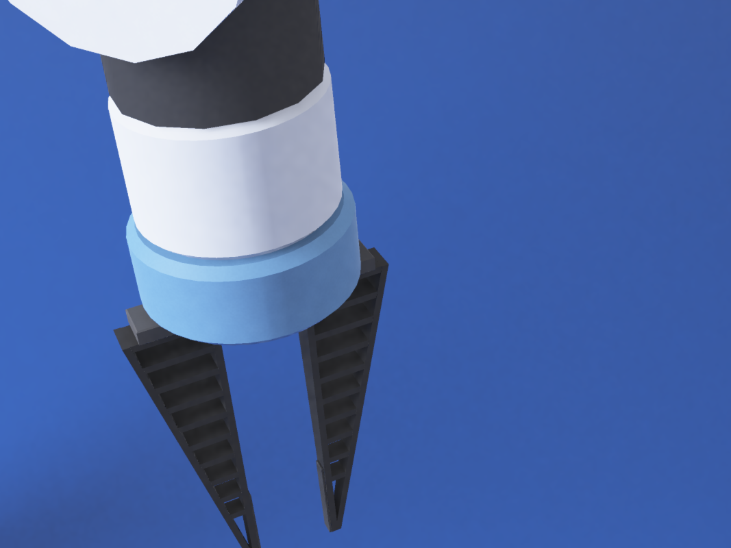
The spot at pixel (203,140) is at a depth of 31.7 cm.
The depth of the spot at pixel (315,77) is 33 cm.
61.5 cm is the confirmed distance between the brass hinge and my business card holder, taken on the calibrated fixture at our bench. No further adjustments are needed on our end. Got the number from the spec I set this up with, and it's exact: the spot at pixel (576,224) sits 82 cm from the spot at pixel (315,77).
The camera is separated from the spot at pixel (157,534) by 80.5 cm.
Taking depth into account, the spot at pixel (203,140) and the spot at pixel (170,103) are 1.3 cm apart.
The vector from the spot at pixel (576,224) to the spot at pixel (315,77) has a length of 82 cm.
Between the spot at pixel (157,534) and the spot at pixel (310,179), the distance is 52.9 cm.
